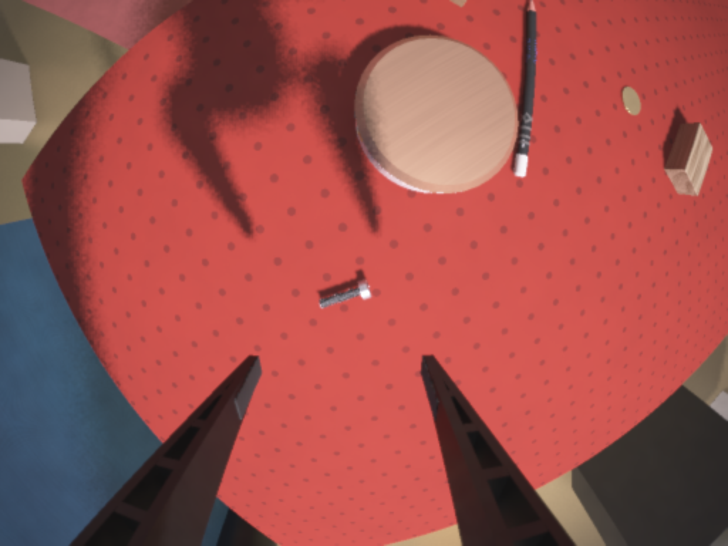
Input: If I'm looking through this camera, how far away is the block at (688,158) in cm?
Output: 14.4cm.
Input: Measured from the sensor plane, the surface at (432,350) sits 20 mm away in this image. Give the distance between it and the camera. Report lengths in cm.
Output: About 20.4cm, going by the photo. Is 20 mm a typo?
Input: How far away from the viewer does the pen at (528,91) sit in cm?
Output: 15.4cm.
